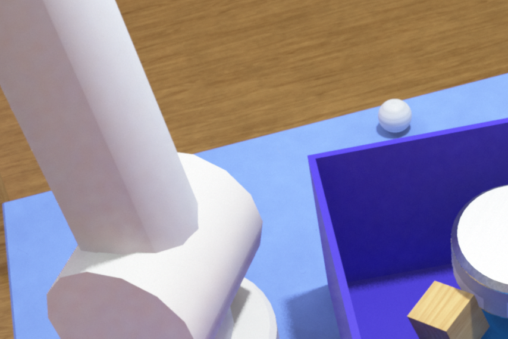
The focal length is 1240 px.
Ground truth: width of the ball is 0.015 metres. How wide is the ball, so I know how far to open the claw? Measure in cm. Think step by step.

True size ~ 1.5 cm (your figure)
So the width is 1.5 cm.
